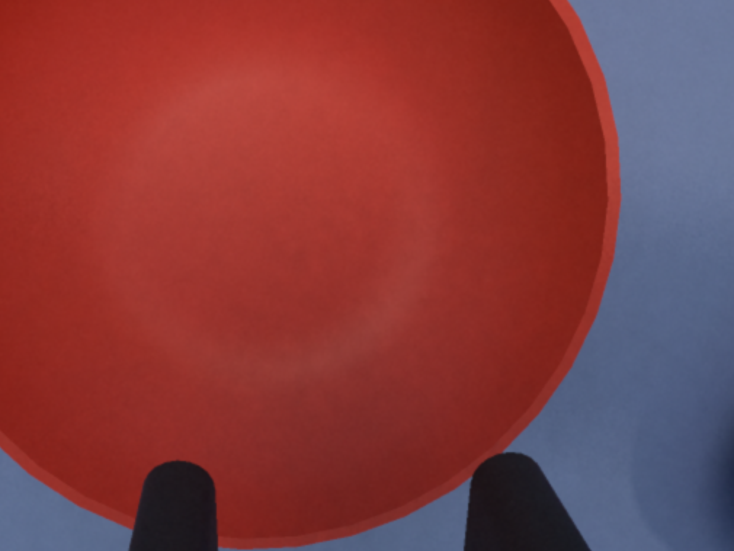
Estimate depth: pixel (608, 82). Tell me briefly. Looks like 8 inches.
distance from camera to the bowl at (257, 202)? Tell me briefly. It's about 7 inches away.
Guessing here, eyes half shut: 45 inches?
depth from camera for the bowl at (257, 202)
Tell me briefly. It's 7 inches away.
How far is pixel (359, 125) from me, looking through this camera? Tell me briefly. Close to 7 inches.
